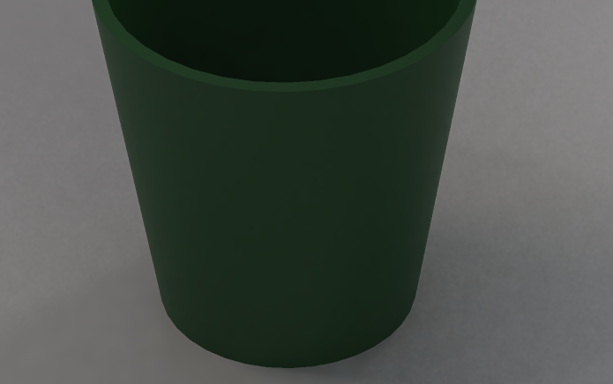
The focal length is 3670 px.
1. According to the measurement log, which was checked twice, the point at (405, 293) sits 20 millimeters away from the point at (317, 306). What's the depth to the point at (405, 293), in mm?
621 millimeters
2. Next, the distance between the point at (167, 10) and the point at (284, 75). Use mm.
28 millimeters
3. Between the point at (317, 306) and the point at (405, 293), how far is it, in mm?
20 millimeters
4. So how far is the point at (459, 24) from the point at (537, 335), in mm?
66 millimeters
